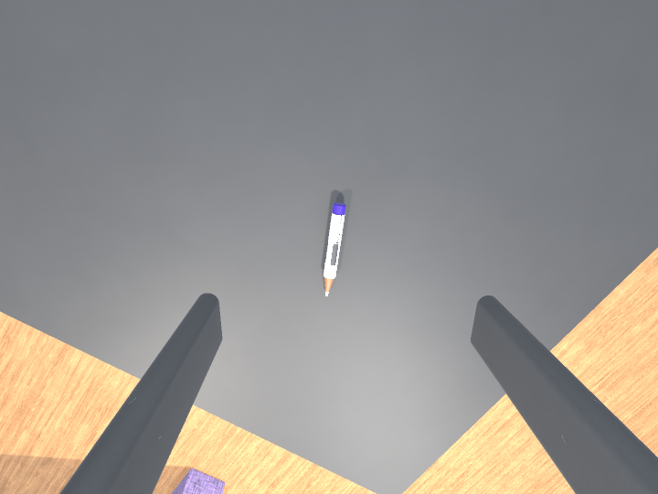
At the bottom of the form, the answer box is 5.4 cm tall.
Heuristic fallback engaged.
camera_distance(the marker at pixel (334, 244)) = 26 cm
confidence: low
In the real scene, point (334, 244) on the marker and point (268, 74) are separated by 16.6 cm, point to point.
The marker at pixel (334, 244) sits 34.7 cm from the camera.
